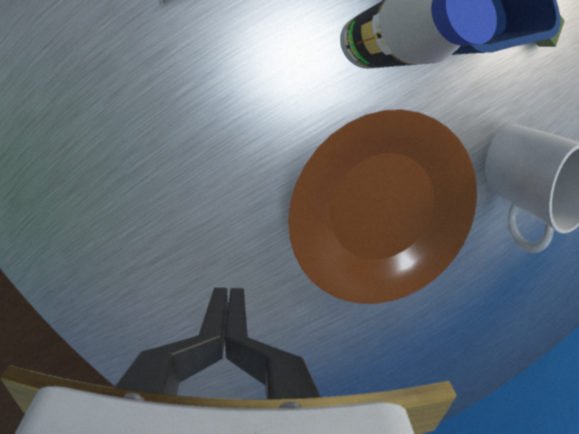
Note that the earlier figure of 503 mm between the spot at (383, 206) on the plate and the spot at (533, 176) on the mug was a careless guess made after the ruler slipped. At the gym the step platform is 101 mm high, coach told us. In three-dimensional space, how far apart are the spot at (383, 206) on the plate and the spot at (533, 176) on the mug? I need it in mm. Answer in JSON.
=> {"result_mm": 145}
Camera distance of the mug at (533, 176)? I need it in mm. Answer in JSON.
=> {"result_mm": 236}
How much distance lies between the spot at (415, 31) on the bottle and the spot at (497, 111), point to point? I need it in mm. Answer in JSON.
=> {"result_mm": 206}
